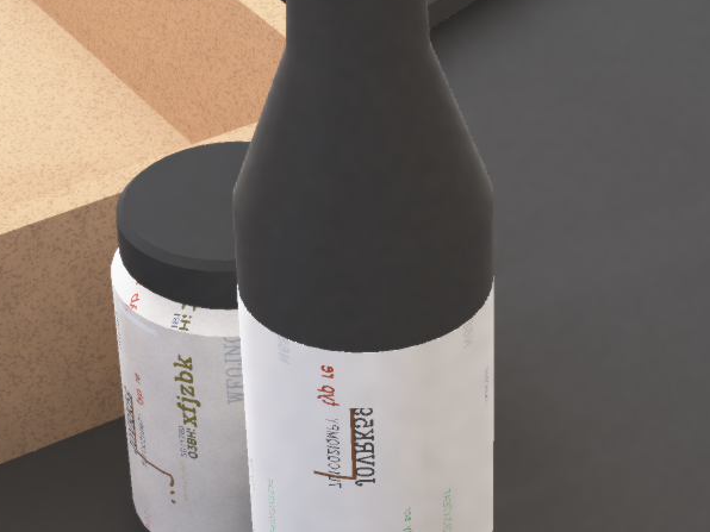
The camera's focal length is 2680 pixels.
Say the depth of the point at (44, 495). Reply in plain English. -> Measured from the camera, the point at (44, 495) is 74.4 cm away.
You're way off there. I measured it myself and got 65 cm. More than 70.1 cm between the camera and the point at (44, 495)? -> No.
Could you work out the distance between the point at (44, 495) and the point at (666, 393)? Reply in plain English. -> Straight-line distance, the point at (44, 495) to the point at (666, 393): 15.8 cm.
